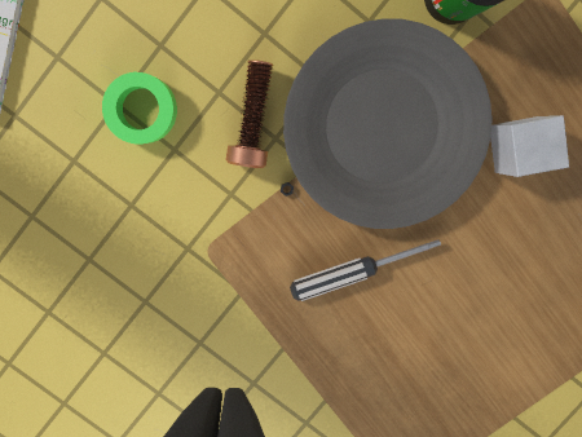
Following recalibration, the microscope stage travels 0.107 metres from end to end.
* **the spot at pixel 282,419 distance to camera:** 0.449 metres.
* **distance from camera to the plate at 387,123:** 0.407 metres.
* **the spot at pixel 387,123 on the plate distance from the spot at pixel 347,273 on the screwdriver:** 0.12 metres.
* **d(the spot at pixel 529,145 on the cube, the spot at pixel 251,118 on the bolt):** 0.2 metres.
